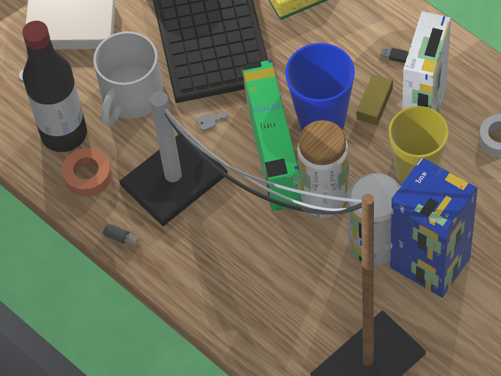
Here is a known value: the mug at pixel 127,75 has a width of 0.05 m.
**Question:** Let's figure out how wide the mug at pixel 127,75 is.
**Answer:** 0.05 m wide.

